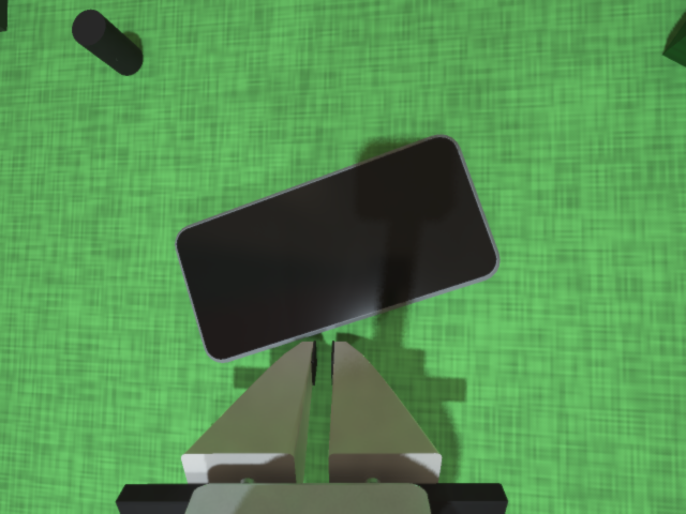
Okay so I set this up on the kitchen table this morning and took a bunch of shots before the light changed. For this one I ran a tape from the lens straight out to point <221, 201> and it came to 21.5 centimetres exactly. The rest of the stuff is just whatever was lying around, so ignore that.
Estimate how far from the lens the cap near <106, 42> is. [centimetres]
19.9

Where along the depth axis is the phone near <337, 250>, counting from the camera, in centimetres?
19.5

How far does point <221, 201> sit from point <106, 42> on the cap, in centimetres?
10.5

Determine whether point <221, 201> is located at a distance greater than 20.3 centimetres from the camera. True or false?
true

